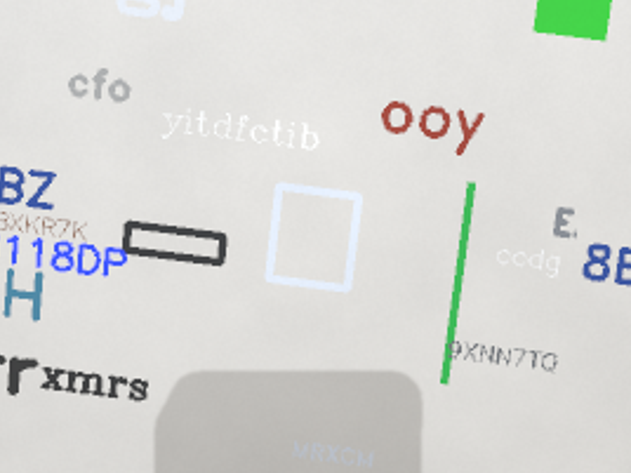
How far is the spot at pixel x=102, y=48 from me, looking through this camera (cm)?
~25.2 centimeters

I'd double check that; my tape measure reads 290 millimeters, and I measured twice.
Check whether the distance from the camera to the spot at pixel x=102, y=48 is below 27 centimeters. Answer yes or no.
No

